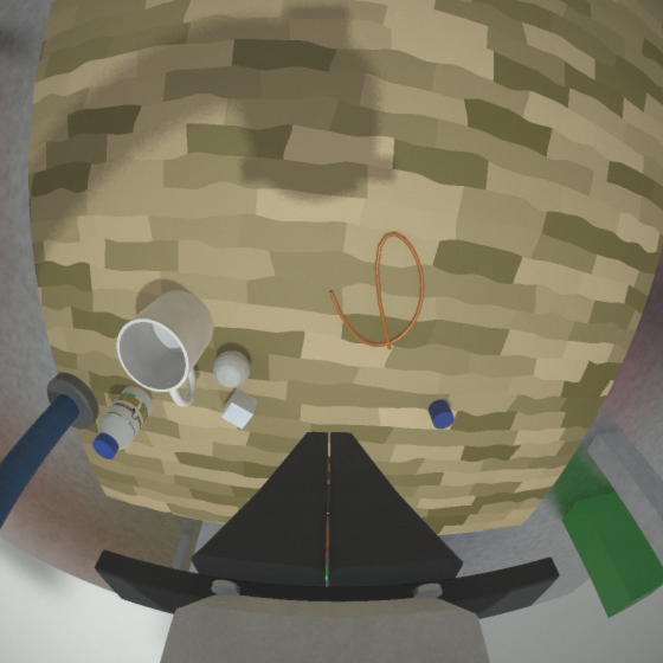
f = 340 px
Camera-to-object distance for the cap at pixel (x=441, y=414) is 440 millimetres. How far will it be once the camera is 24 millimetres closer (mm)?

416

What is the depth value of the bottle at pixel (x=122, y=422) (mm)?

390

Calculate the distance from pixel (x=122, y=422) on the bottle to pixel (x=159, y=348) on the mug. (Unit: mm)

116

